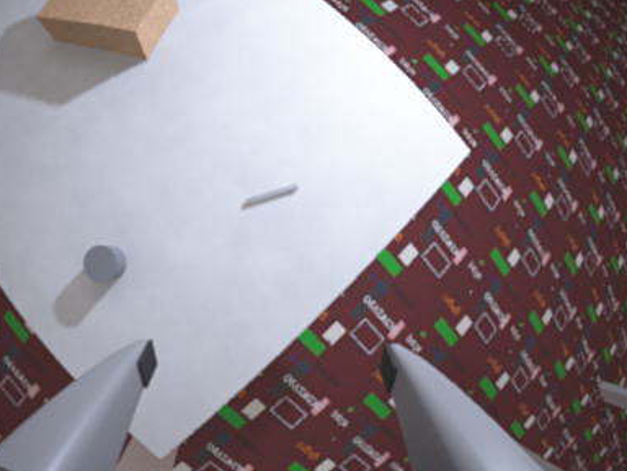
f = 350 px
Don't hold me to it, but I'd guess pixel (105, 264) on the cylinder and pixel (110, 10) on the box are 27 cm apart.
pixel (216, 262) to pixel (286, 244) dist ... 8 cm
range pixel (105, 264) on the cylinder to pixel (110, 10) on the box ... 30 cm
